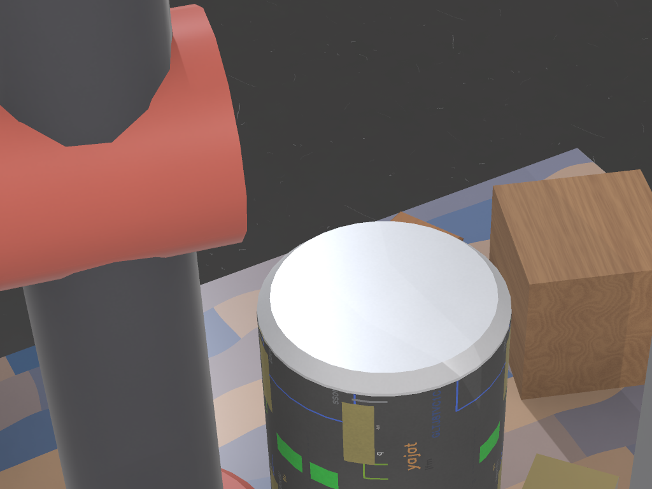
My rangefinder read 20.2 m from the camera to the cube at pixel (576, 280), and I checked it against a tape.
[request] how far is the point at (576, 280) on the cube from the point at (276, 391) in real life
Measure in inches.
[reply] About 5.3 inches.
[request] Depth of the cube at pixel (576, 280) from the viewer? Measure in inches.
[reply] It looks closer to 20.2 inches, so I'd double-check that 20.2 m.
